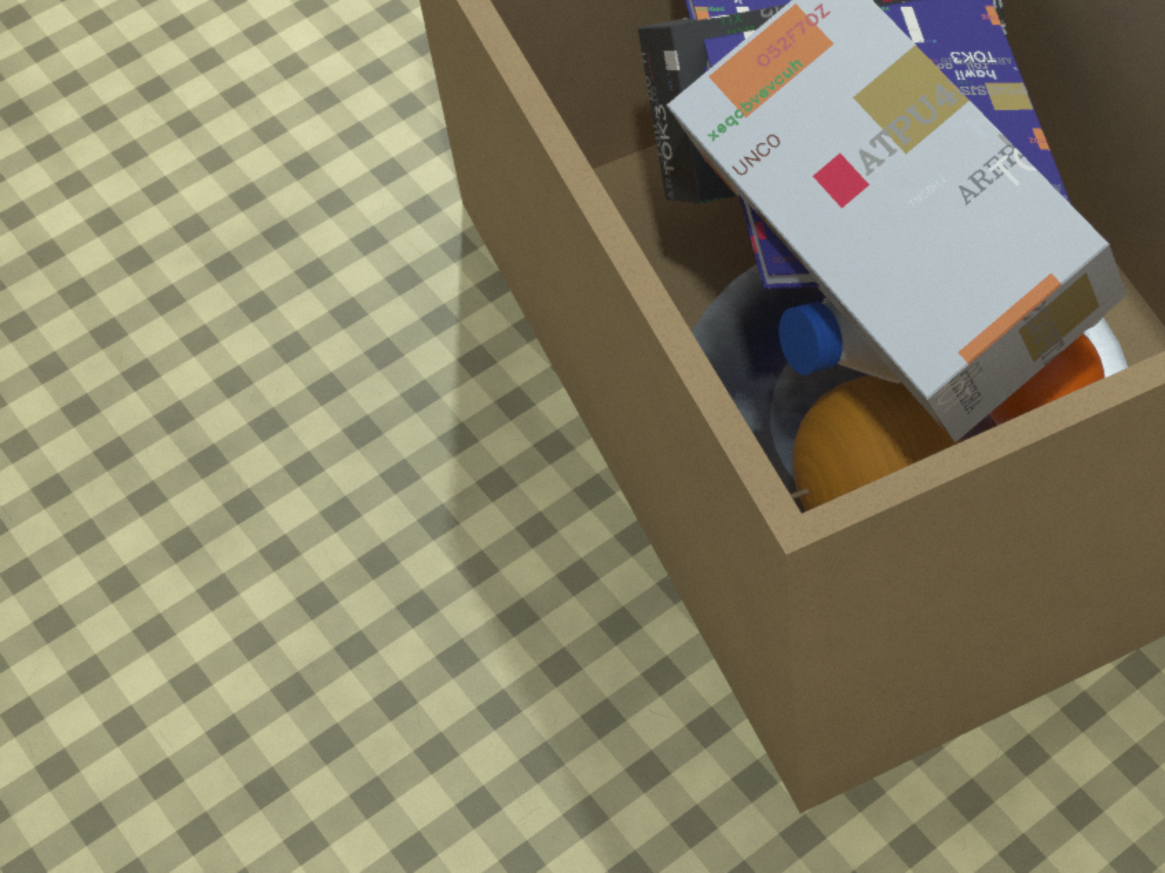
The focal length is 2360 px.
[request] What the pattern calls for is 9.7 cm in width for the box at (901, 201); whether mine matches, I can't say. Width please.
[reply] 9.8 cm
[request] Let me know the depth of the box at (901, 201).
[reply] 98.1 cm
